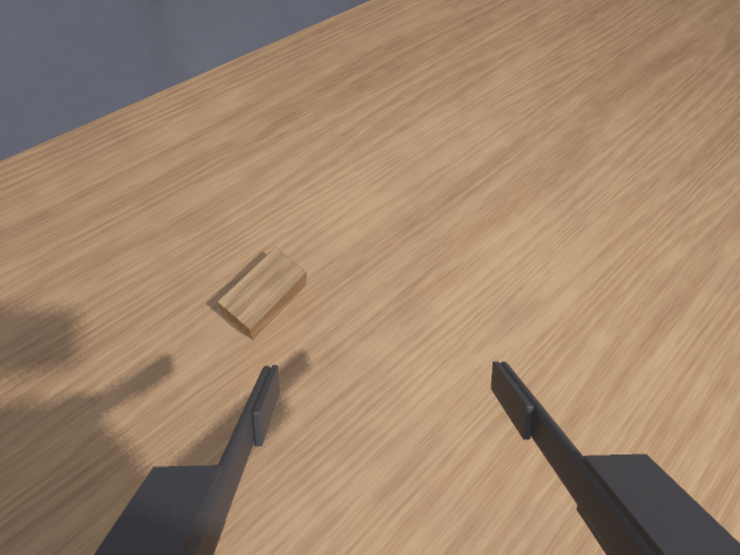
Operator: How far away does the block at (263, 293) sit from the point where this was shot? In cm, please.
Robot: 26cm
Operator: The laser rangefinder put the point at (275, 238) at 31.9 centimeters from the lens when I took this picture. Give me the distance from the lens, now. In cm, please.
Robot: 31.9cm
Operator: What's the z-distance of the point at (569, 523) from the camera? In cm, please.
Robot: 27.6cm
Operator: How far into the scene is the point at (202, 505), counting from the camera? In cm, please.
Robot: 7.7cm
